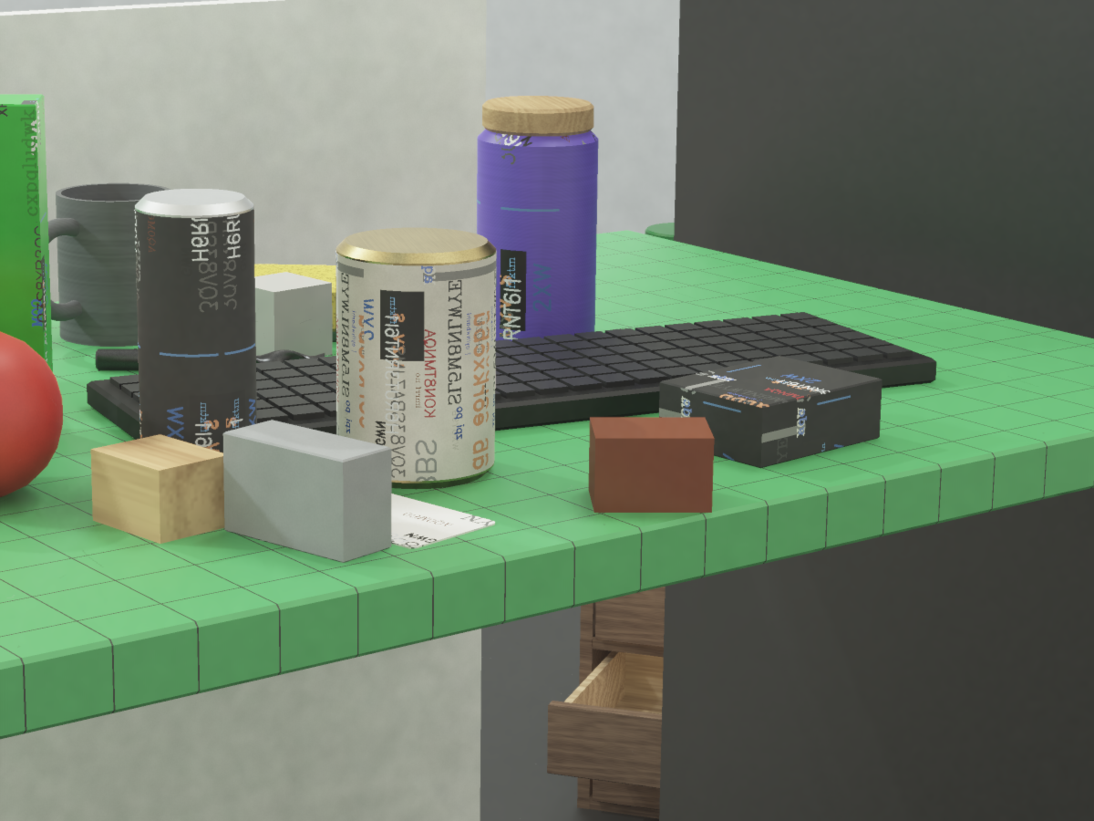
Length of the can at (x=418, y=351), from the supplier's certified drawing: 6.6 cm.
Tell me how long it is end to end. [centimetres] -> 6.6 cm.
